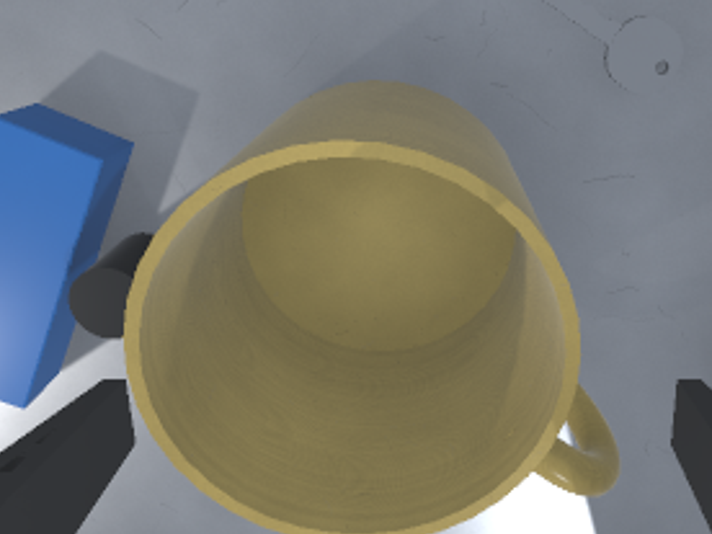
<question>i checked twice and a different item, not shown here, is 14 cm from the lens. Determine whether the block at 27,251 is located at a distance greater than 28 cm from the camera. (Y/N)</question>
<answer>N</answer>
